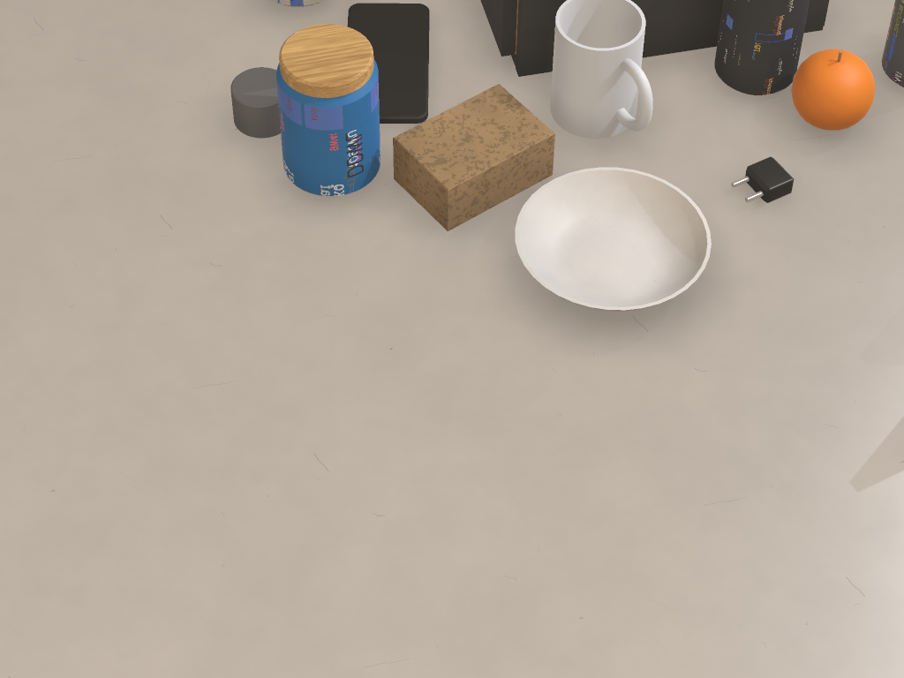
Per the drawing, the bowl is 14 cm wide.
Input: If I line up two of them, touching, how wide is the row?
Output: 28 cm
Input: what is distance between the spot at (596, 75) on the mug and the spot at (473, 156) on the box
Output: 12 cm
